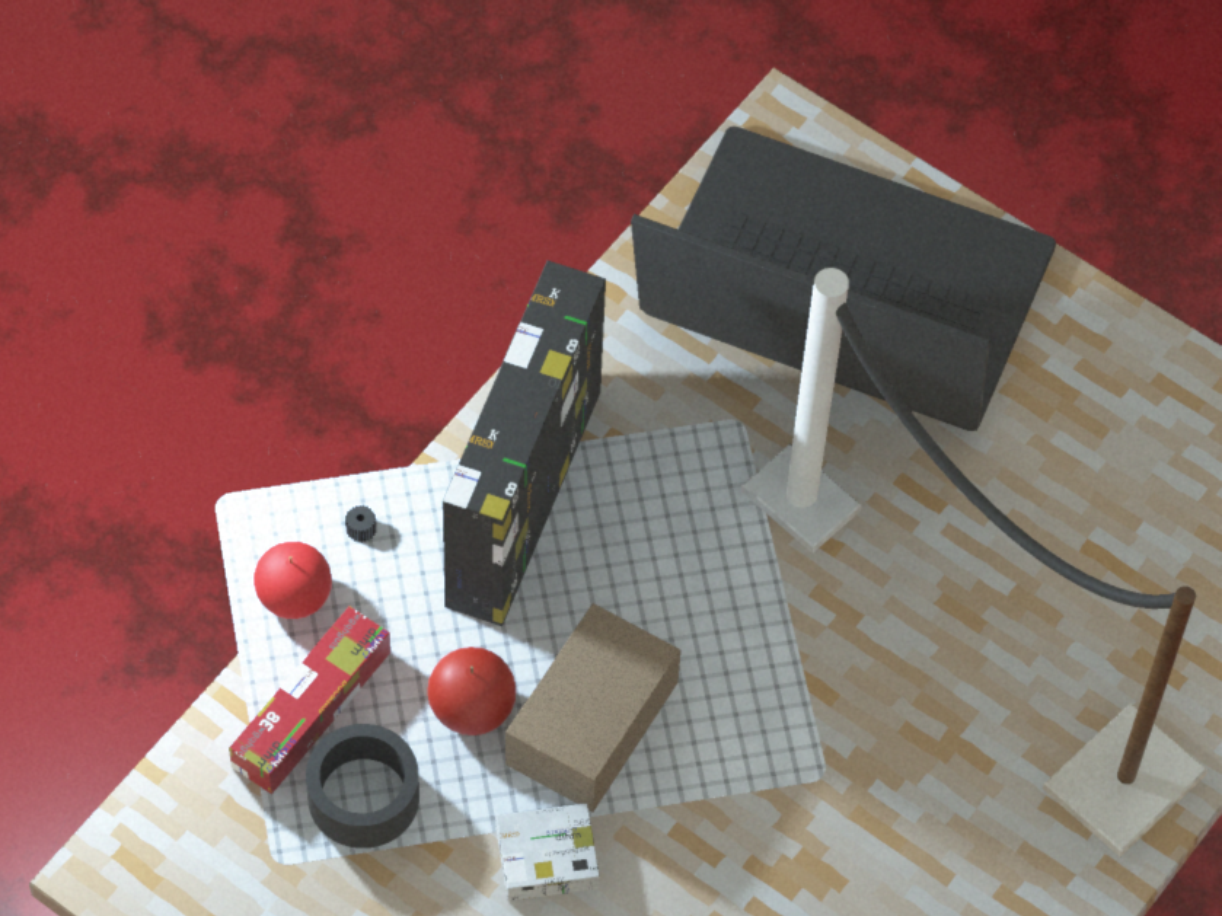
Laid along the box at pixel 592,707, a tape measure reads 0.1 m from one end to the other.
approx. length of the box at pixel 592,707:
0.1 m.
